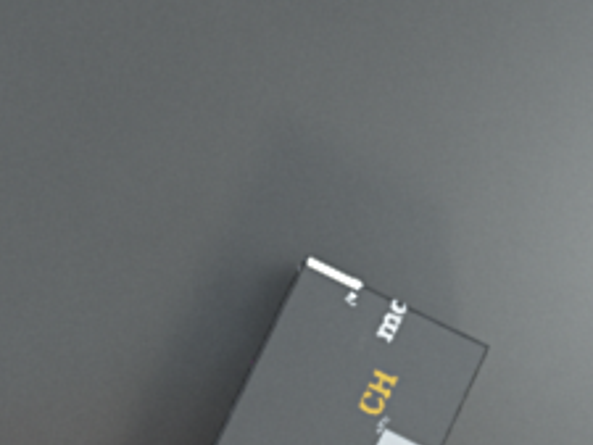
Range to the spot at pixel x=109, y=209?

around 8.7 in

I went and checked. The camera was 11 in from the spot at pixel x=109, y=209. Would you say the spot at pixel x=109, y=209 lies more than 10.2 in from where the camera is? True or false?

true

